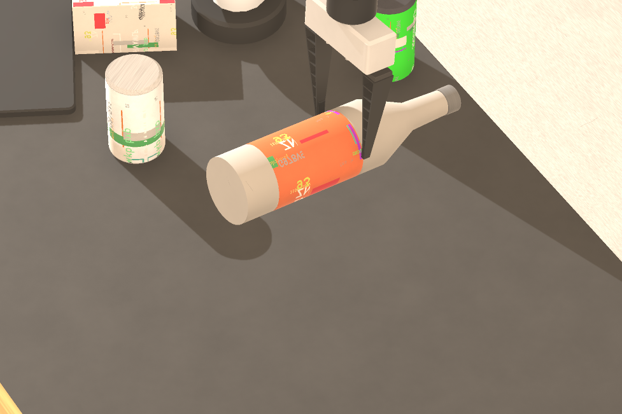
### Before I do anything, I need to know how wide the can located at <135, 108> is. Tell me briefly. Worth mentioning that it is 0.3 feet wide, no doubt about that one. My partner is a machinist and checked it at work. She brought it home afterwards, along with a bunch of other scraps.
Edge to edge, the can located at <135, 108> spans 0.3 feet.

